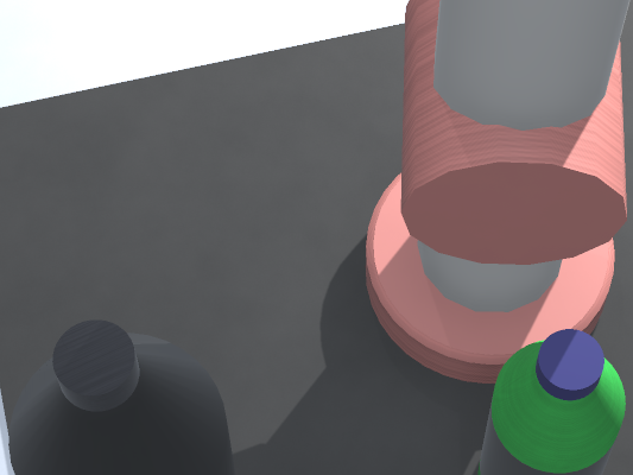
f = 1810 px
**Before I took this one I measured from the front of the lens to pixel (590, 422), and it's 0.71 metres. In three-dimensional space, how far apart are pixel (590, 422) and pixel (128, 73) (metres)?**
0.33

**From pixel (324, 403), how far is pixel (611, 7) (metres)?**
0.285

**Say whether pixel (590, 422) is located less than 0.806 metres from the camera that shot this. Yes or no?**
yes

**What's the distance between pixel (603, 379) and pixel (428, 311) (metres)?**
0.127

